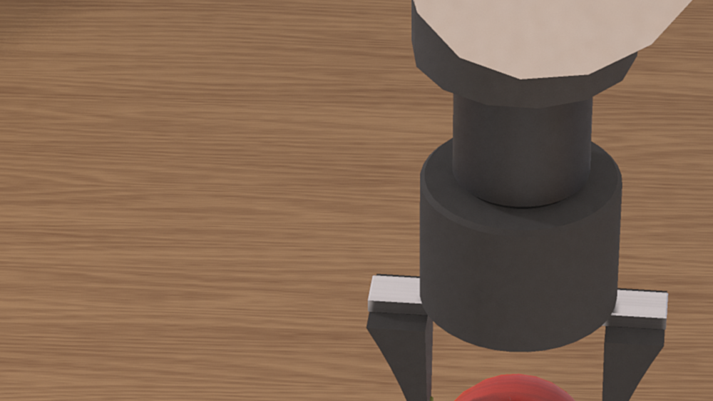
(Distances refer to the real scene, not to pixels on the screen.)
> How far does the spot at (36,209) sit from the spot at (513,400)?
~218.4 centimetres
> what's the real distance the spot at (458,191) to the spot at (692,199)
They're about 227.4 centimetres apart.
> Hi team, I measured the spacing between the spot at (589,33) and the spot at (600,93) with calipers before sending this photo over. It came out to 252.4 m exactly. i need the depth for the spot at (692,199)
It's roughly 328.4 centimetres from the lens.
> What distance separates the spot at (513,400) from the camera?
109.8 centimetres or so.
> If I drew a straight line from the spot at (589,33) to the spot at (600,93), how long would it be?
252.4 m can't be right. It looks like about 252.4 centimetres.
